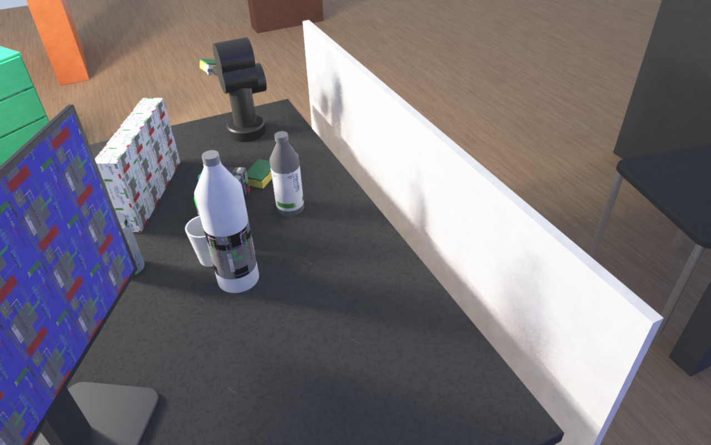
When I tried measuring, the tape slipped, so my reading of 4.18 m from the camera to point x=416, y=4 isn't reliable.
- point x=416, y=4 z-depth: 4.47 m
